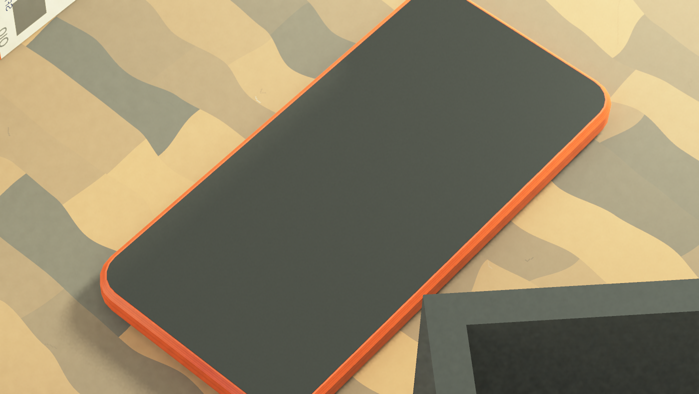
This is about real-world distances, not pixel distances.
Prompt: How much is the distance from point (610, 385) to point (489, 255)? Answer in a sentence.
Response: Measured point to point, point (610, 385) and point (489, 255) are 3.4 inches apart.

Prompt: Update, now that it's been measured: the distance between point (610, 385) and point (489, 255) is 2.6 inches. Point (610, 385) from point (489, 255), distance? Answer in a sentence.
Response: A straight line from point (610, 385) to point (489, 255) would be 2.6 inches long.

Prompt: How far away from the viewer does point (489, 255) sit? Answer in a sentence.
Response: Relative to the camera, point (489, 255) sits at a depth of 17.8 inches.

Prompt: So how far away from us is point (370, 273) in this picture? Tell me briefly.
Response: The z-distance from the camera to point (370, 273) is 17.4 inches.

